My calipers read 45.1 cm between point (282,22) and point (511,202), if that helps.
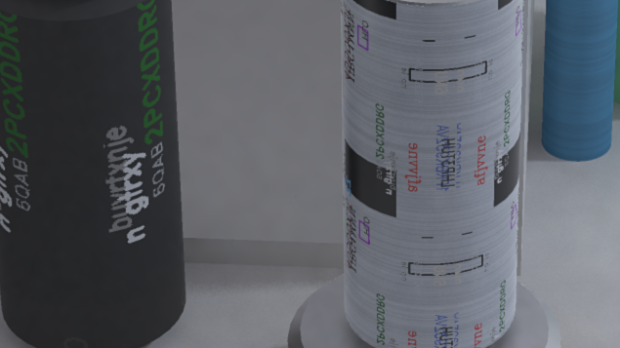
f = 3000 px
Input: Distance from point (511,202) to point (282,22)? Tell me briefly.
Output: You said it's 45.1 cm.
